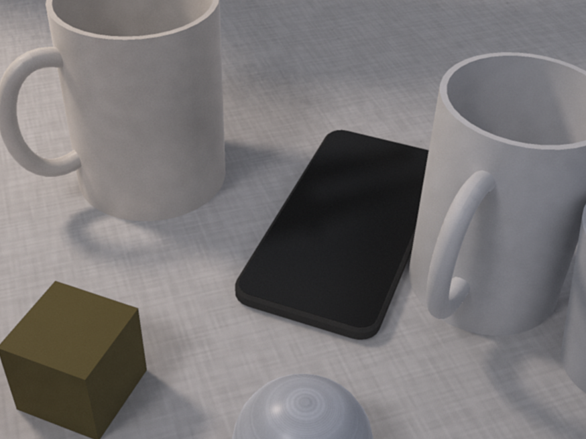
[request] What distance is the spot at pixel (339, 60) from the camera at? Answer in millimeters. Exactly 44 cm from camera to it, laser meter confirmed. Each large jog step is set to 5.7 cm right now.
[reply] Along the camera's viewing axis, the spot at pixel (339, 60) is 440 millimetres out.
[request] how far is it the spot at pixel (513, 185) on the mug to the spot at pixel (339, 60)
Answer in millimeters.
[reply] Measured point to point, the spot at pixel (513, 185) on the mug and the spot at pixel (339, 60) are 205 millimetres apart.
